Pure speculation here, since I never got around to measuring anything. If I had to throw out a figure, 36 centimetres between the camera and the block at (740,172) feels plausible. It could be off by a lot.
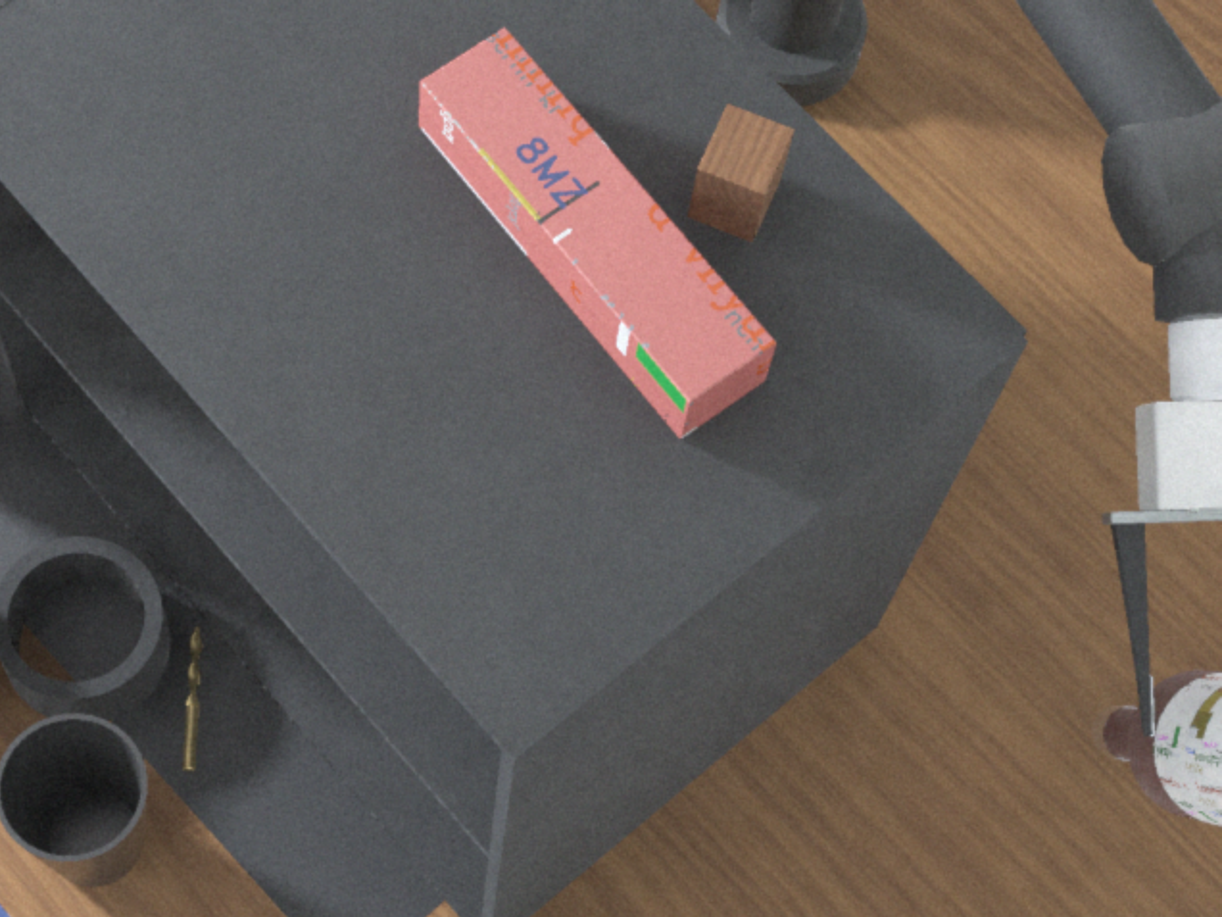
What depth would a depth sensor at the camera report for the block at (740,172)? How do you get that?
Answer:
True span ≈ 3.3 cm
Edge pixels: (704, 158), (775, 187)
Span in pixels = √((775 - 704)² + (187 - 158)²) = 77 px
Focal length ≈ 2510 px
Distance = focal length × true span / span in pixels = 2510 × 3.3 / 77 = 107.6 cm
